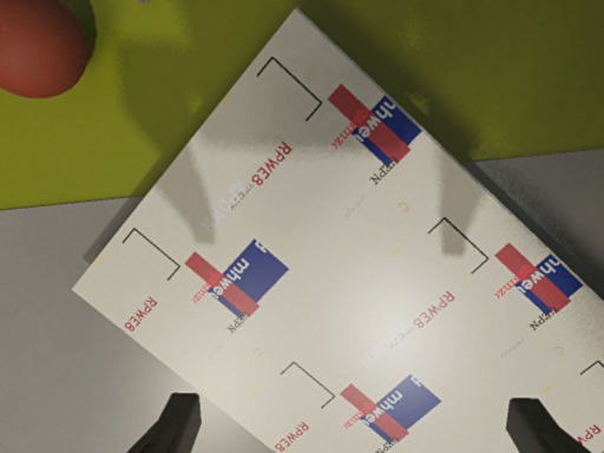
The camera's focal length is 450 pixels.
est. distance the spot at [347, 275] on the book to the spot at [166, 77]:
11.1 centimetres.
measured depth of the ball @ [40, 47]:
15.3 centimetres.
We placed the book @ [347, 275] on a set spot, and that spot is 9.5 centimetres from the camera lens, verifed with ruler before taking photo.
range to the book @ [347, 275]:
9.5 centimetres.
